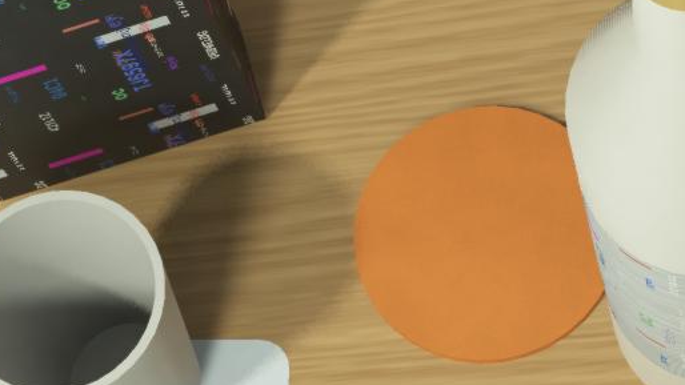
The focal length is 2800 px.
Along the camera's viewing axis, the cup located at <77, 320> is 94.5 cm out.
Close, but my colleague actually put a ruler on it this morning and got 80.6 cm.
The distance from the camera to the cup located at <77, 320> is 80.6 cm.
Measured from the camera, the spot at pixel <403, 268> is 81.1 cm away.
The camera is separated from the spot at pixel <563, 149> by 81.6 cm.
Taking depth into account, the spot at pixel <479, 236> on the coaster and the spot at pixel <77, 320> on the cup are 11.8 cm apart.
